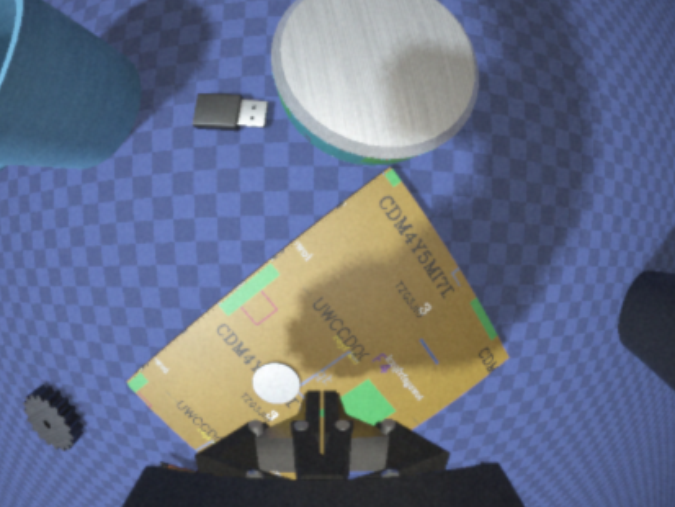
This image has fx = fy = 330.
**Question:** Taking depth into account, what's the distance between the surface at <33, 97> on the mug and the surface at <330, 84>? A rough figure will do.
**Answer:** 11 centimetres

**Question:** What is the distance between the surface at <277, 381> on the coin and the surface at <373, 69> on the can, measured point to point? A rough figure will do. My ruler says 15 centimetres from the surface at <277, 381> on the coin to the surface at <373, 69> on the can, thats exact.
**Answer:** 15 centimetres

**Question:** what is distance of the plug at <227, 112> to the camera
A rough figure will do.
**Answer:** 14 centimetres

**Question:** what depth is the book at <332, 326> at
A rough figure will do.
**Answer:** 16 centimetres

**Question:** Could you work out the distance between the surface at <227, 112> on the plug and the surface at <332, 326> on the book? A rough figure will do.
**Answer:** 11 centimetres

